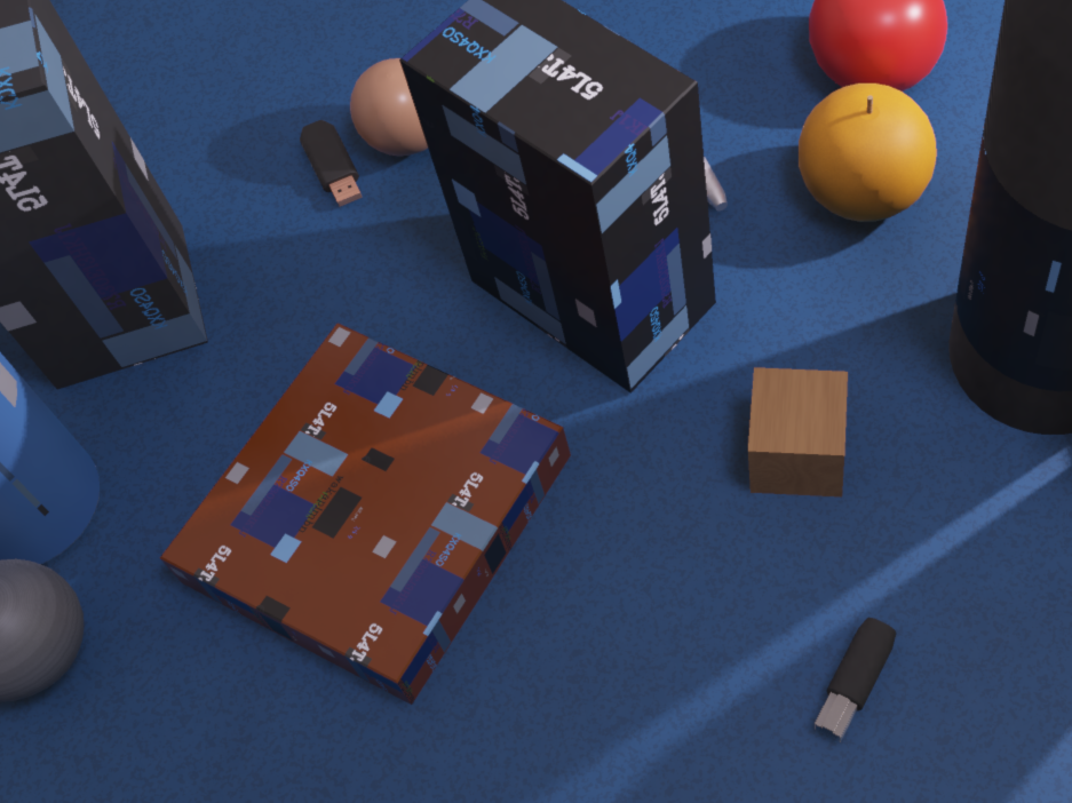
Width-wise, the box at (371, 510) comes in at 12.2 cm.
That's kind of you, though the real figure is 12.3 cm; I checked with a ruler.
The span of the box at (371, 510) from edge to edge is 12.3 cm.
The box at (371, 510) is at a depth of 65.7 cm.
